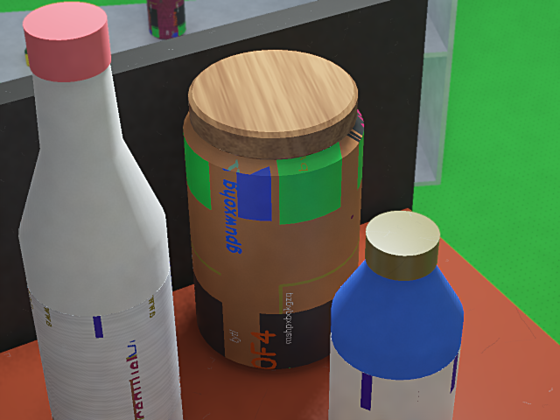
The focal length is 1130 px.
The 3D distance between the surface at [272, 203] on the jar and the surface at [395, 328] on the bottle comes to 9 cm.
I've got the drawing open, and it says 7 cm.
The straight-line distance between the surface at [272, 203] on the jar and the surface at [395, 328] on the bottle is 7 cm.
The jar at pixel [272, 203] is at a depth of 39 cm.
